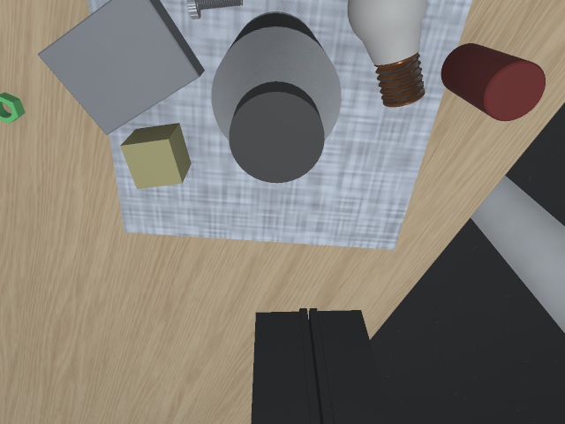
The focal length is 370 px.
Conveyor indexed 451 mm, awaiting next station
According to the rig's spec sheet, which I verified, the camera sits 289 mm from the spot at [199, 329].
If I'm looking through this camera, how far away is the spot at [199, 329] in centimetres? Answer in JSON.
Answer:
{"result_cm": 28.9}
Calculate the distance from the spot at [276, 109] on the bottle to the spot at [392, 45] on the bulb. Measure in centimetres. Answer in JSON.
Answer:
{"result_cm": 9.5}
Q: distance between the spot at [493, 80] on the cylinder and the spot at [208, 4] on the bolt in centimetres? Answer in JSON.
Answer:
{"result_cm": 12.4}
